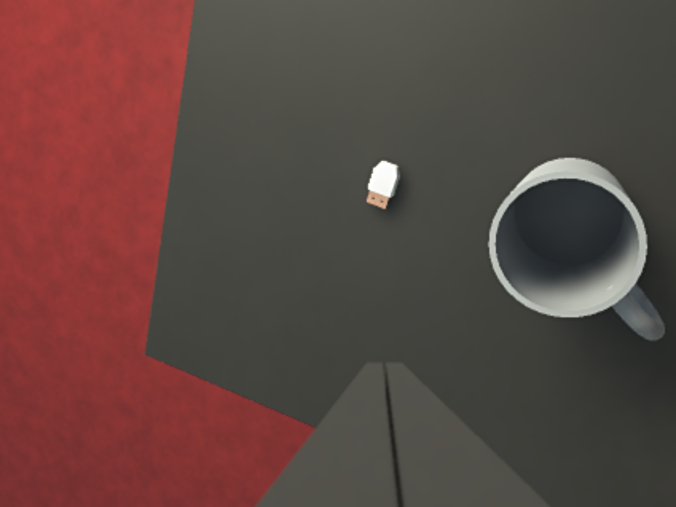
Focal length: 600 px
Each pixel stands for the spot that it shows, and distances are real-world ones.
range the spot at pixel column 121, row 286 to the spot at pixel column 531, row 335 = 59.4 inches
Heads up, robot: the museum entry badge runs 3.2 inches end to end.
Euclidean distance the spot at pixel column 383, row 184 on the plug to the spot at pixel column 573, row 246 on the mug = 4.9 inches
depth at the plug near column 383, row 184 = 15.4 inches
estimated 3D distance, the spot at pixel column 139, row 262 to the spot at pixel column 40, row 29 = 27.1 inches
